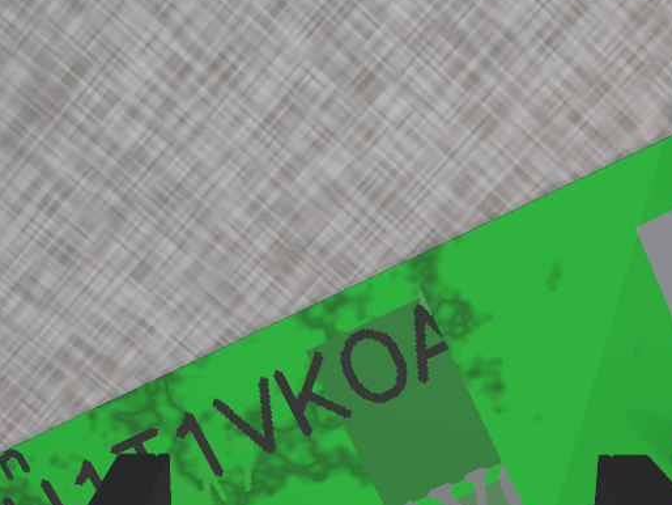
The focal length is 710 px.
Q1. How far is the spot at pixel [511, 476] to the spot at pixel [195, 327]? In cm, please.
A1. 12.9 cm

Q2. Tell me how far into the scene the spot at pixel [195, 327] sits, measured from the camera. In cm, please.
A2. 25.8 cm

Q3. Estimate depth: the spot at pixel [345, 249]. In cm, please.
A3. 25.3 cm

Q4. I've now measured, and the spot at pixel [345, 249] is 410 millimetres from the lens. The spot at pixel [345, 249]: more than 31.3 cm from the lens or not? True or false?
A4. true

